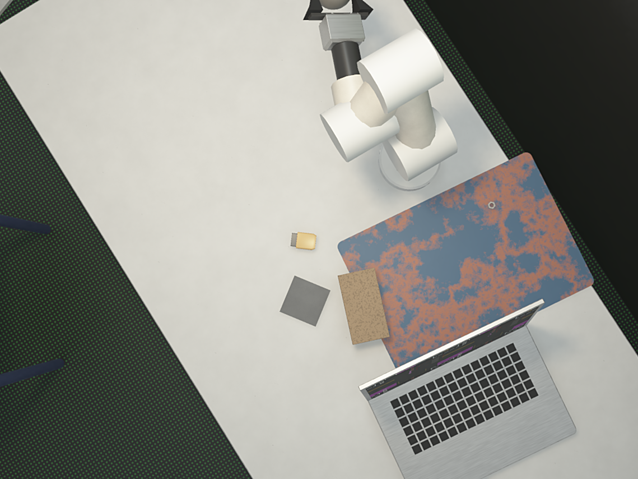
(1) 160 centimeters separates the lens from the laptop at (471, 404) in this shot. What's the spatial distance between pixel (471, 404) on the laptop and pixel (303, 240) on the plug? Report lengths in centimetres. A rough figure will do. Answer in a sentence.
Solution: A string stretched from pixel (471, 404) on the laptop to pixel (303, 240) on the plug would measure 52 centimeters.
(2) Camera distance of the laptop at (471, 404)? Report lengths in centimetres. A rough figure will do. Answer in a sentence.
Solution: The laptop at (471, 404) is at a depth of 160 centimeters.
